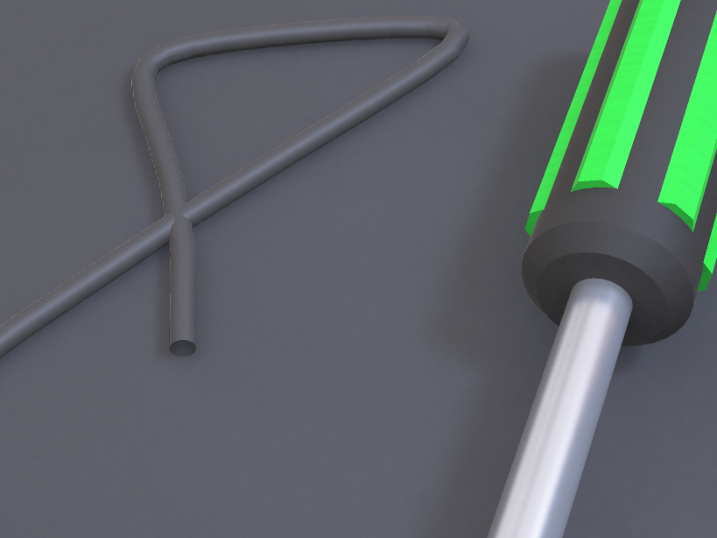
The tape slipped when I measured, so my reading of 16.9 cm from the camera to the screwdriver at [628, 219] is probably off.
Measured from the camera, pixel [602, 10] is 30.6 cm away.
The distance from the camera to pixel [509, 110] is 28.8 cm.
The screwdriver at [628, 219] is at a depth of 23.5 cm.
